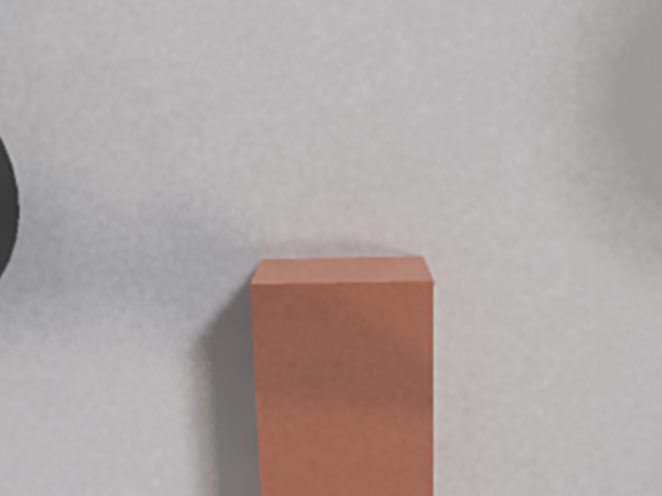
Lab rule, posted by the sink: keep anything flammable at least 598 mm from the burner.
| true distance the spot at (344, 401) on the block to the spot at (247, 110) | 61 mm. |
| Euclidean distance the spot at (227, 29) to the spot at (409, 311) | 66 mm. |
